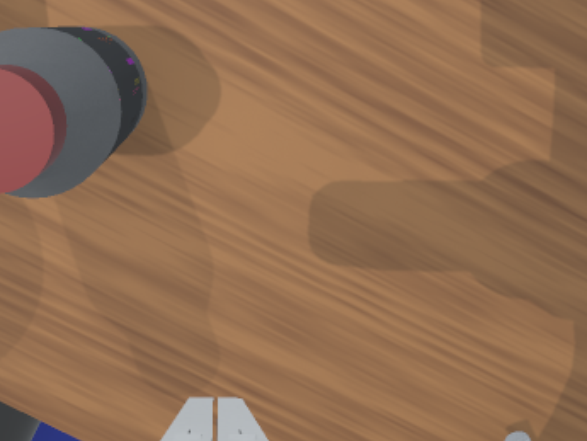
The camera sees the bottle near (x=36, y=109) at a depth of 16 cm.
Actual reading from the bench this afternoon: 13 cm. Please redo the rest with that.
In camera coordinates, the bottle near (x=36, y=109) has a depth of 13 cm.
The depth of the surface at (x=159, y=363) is 24 cm.
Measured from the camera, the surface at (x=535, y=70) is 22 cm away.
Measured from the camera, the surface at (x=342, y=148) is 22 cm away.
